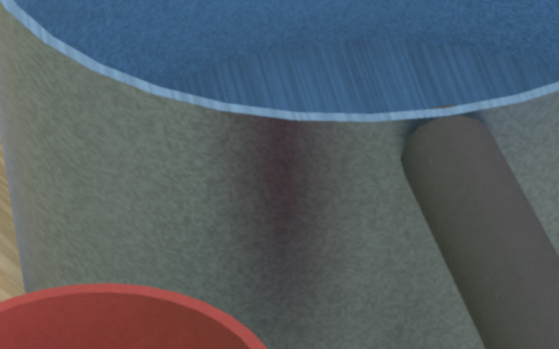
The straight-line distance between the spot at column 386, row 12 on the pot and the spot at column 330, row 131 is 21.7cm.
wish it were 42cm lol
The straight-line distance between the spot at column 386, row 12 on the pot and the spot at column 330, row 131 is 21.7cm.
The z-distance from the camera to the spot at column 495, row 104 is 60.9cm.
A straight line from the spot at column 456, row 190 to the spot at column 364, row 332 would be 7.9cm long.
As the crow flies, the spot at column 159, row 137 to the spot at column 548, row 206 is 9.3cm.
